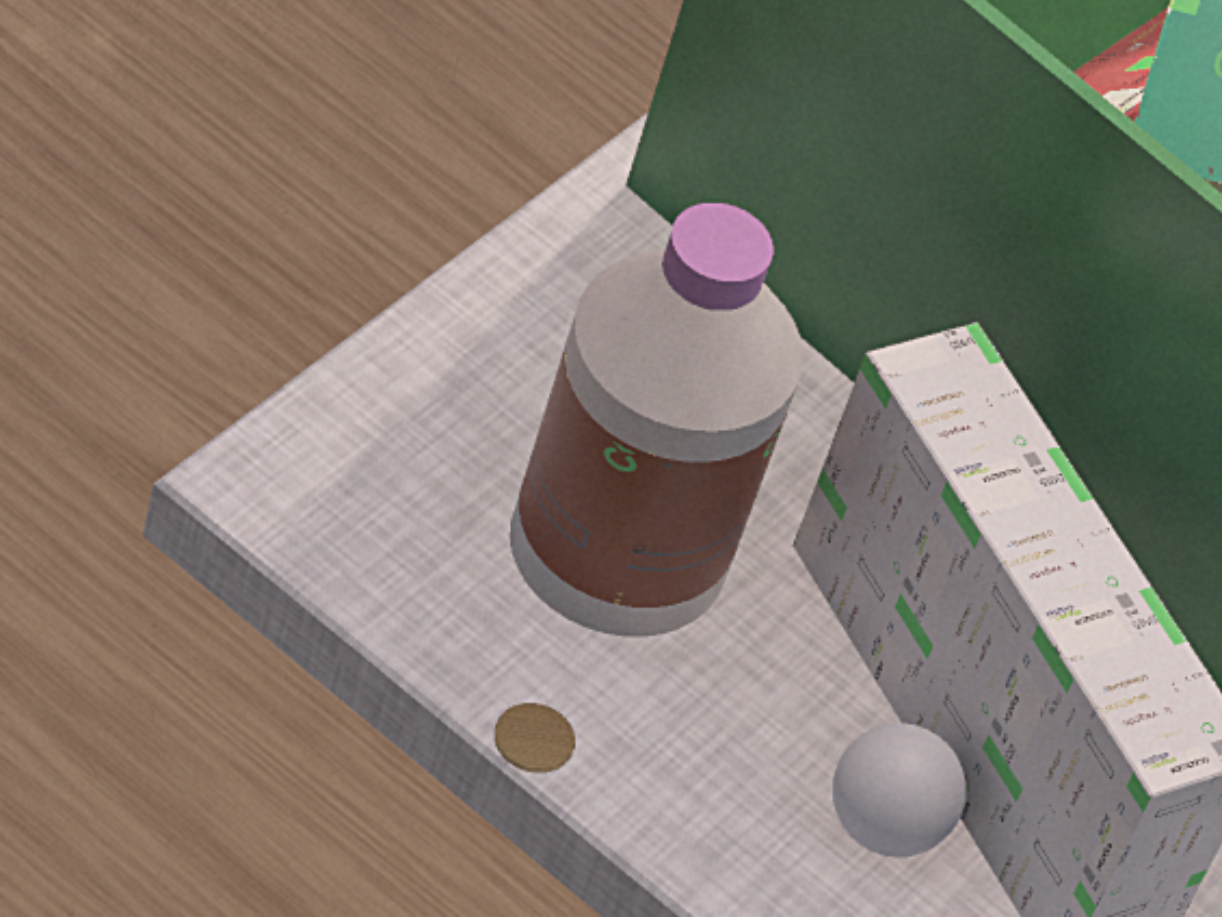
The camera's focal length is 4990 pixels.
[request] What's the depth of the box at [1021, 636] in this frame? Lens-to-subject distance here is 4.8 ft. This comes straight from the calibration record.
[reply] 4.8 ft
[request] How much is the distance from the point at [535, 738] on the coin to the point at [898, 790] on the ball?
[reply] roughly 0.4 ft
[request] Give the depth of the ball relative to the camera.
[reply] roughly 4.9 ft
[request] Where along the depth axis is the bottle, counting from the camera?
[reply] roughly 4.8 ft
